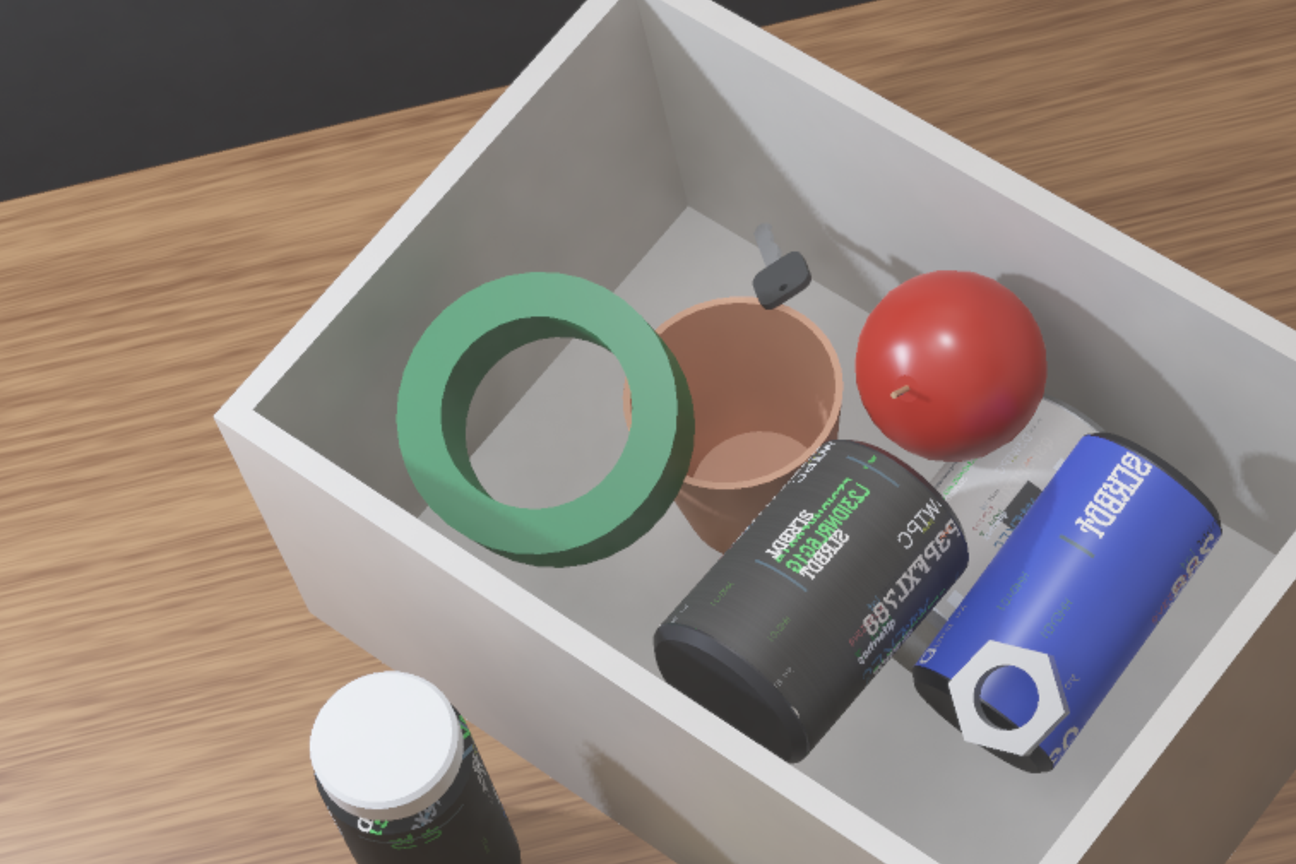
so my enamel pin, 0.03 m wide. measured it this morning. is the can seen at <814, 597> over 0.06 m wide Yes.
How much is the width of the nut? Around 0.05 m.
